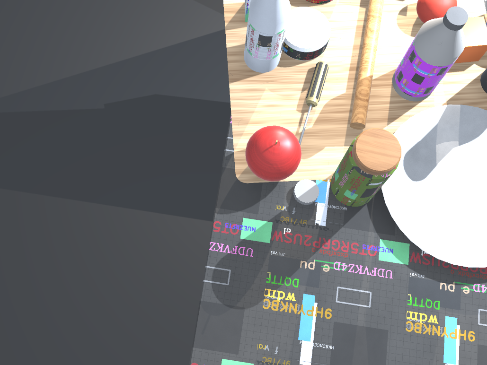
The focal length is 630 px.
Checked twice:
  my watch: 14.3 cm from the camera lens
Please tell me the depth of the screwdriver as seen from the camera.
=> 100.4 cm
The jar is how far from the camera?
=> 82.3 cm
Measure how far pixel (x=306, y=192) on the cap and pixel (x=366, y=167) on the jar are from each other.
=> 15.2 cm
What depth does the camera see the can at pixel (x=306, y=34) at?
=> 101.8 cm
